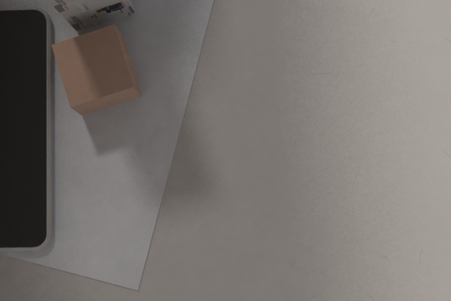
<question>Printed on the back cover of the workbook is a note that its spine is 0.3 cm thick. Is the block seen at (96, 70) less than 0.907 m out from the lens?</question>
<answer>Yes.</answer>
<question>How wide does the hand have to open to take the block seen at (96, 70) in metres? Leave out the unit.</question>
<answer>0.043</answer>
